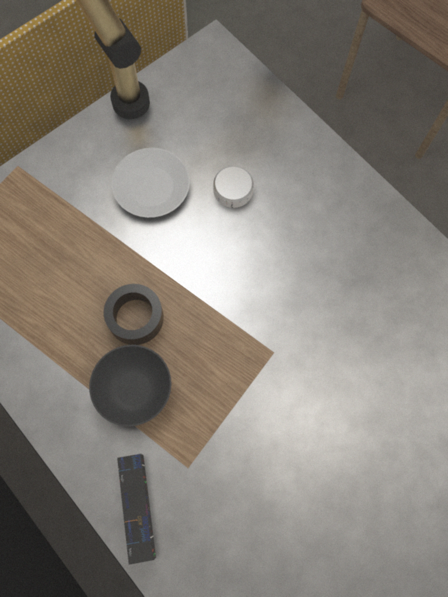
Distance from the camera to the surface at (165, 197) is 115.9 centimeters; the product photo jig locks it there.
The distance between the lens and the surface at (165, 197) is 115.9 centimeters.
